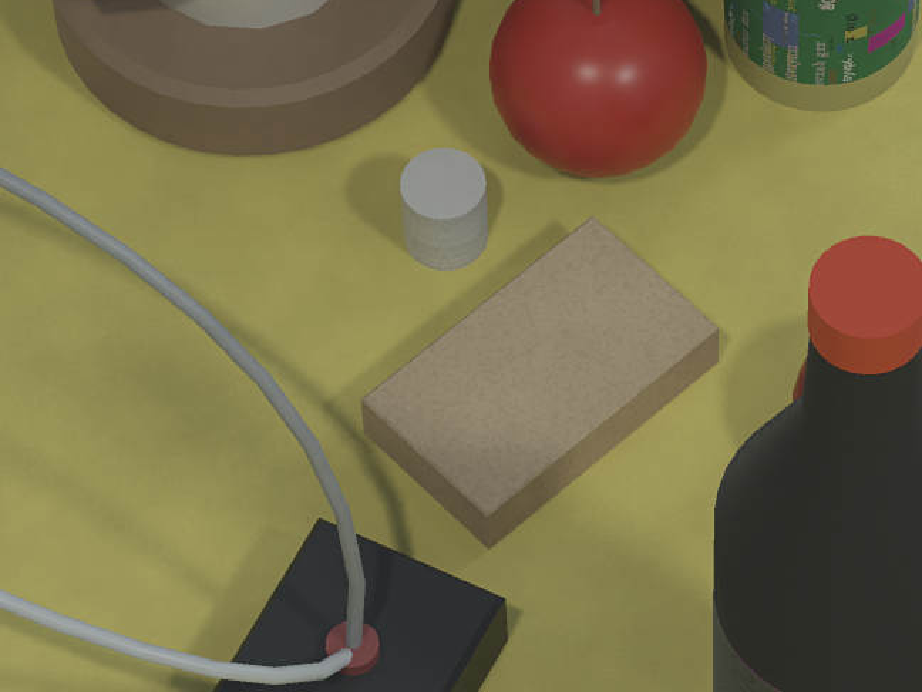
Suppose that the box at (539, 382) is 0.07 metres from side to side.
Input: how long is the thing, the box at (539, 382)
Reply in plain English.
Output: 0.12 metres.
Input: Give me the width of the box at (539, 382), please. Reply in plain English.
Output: 0.07 metres wide.
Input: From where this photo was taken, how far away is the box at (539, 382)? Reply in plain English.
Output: The depth is 2.04 metres.
